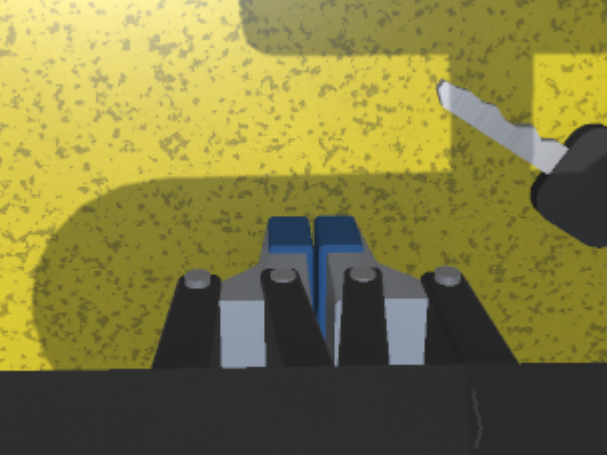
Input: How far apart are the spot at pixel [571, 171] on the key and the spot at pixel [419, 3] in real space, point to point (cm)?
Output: around 4.9 cm
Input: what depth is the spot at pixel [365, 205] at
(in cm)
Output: around 16 cm
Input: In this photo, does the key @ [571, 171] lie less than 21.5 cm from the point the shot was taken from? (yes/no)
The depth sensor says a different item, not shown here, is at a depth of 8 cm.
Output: yes
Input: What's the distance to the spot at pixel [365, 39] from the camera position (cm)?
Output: around 14.5 cm
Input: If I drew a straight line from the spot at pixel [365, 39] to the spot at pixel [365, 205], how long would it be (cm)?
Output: around 3.6 cm
